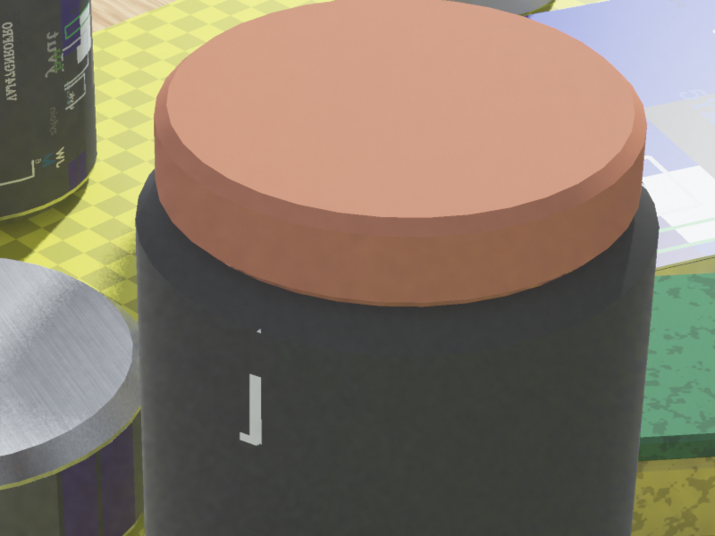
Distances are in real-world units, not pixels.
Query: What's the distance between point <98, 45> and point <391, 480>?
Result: approximately 361 mm
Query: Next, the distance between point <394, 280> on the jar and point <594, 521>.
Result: approximately 62 mm
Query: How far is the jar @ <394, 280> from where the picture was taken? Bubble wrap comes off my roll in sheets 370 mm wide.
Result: approximately 370 mm
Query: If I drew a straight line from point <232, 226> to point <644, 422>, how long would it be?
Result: approximately 172 mm
